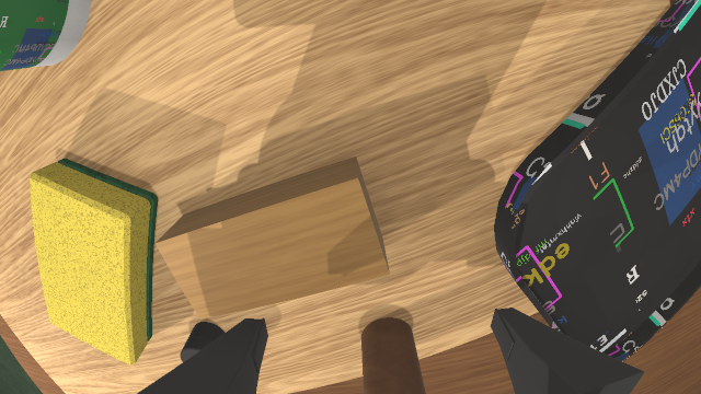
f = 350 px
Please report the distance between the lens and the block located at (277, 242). 11.4 cm
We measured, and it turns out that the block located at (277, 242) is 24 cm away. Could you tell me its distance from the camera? 24 cm
